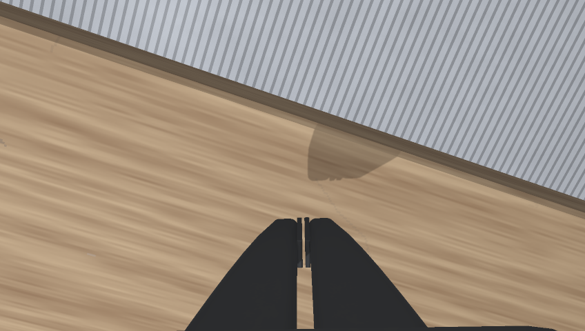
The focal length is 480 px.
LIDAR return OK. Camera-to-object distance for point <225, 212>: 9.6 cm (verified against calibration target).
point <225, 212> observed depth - 9.6 cm
